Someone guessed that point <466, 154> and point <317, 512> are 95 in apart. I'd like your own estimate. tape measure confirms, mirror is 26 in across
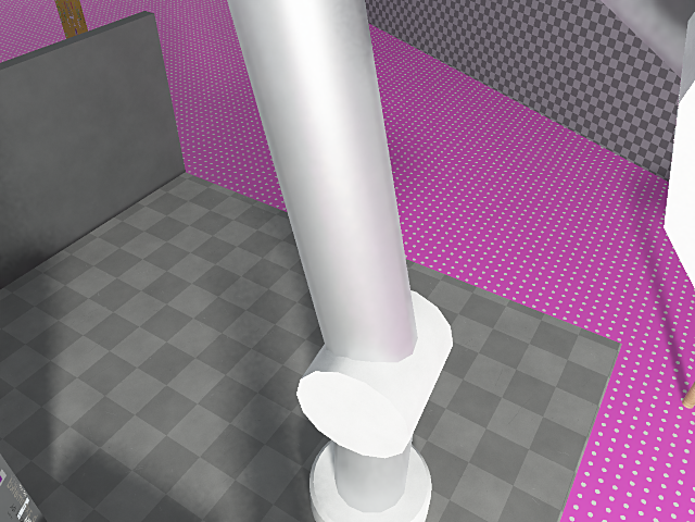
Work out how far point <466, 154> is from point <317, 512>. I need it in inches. 83.9 in
